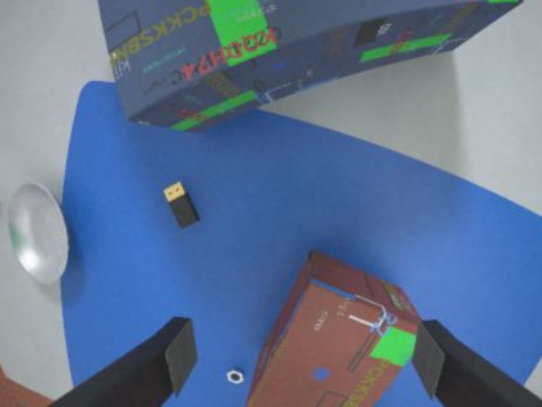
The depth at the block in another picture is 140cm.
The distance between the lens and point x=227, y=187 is 20.6cm.
